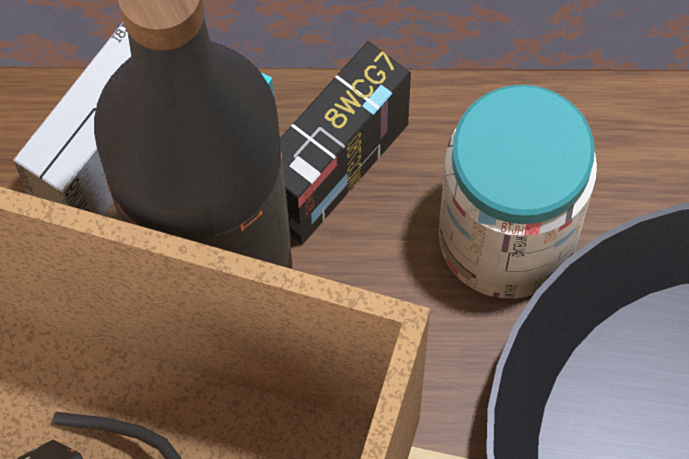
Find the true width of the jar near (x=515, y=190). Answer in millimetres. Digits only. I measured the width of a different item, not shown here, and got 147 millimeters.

66

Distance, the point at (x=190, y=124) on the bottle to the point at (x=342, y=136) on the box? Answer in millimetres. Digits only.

185

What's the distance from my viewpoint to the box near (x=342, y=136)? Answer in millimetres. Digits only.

963

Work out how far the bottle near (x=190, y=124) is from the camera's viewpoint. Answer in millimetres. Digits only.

788

